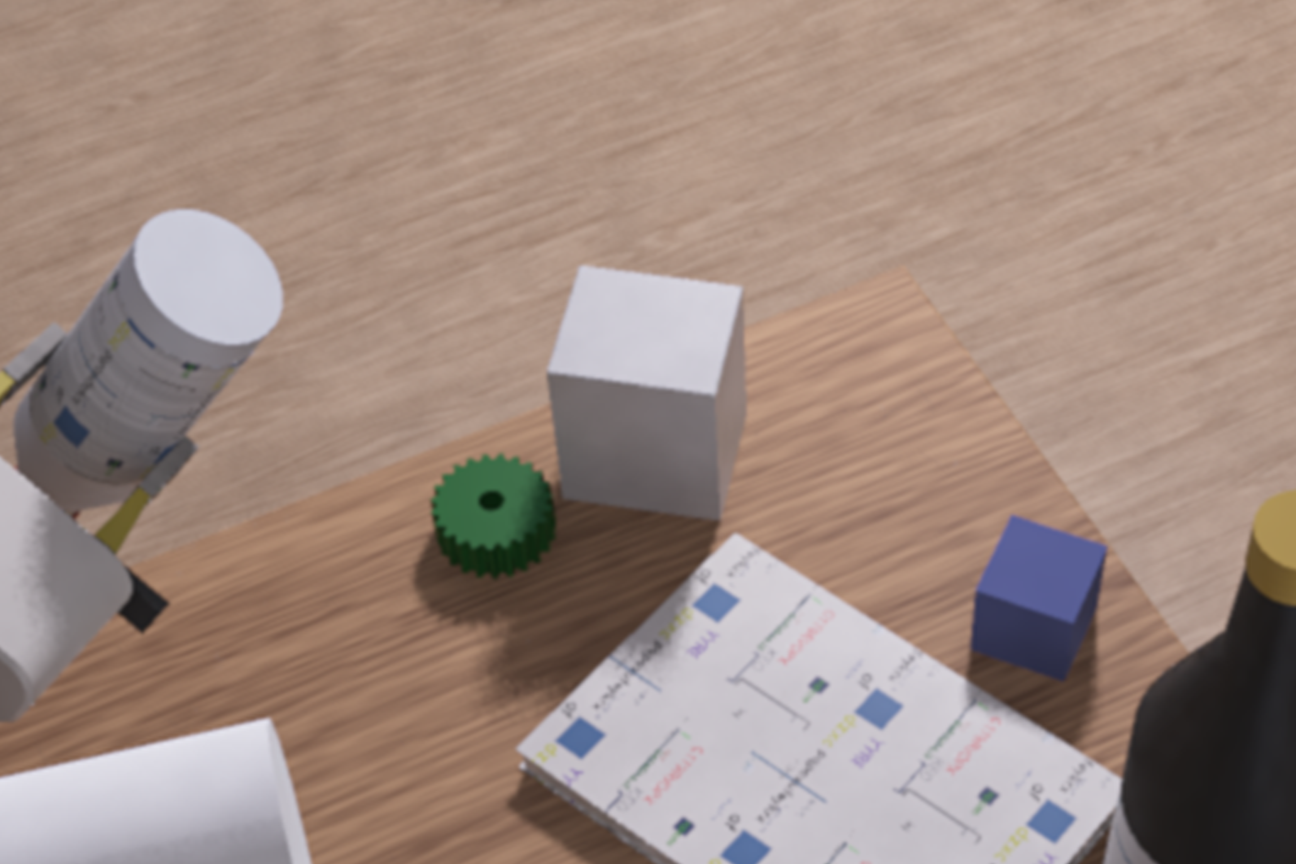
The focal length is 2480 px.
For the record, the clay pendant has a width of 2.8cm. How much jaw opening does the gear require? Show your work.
Distance ≈ 108.2 cm
Edges: (435, 526), (553, 506)
Apparent span = √((553 - 435)² + (526 - 506)²) = 120 px
True span = distance × apparent span / focal length = 108.2 × 120 / 2480 = 5.2 cm
